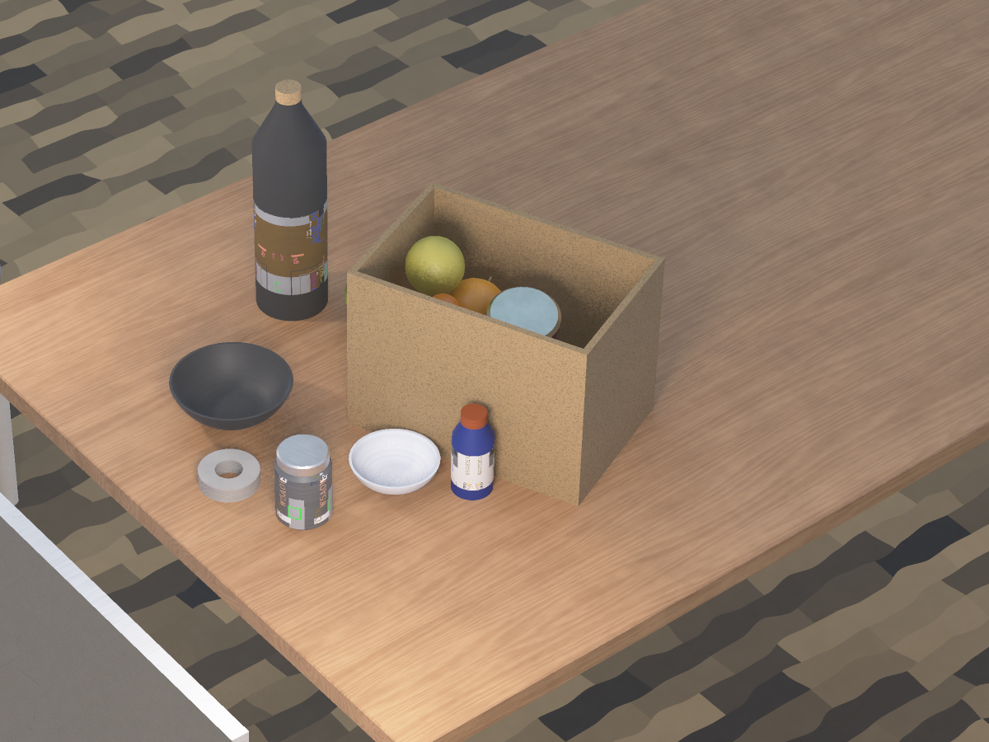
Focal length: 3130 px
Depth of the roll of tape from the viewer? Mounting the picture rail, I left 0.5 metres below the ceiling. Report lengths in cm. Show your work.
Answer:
Physical size ≈ 7.0 cm
Opposite edges: (198, 475), (260, 475)
Size in pixels = 260 − 198 = 62 px
Depth = focal length × physical size ÷ size in pixels = 3130 × 7.0 ÷ 62 = 353.4 cm
